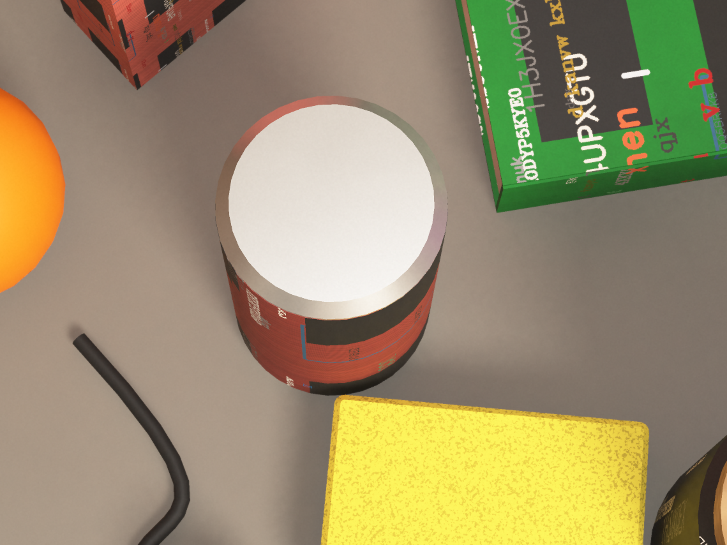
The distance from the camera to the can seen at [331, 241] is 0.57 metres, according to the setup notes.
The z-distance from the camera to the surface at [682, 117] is 0.68 metres.
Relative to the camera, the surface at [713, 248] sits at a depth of 0.7 metres.
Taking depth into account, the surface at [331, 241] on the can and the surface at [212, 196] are 0.14 metres apart.
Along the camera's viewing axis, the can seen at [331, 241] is 0.57 metres out.
